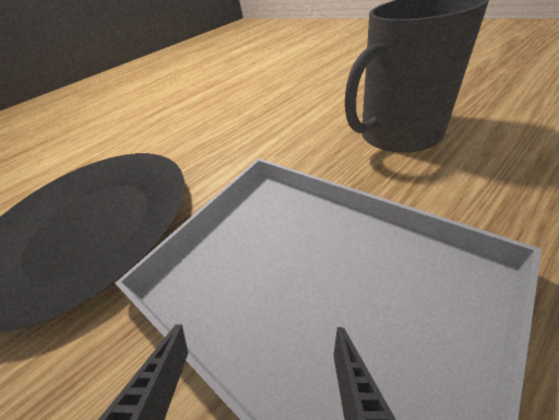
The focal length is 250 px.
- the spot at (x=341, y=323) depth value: 15 centimeters
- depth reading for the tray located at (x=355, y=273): 17 centimeters
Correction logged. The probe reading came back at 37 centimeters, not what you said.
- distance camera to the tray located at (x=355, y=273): 37 centimeters
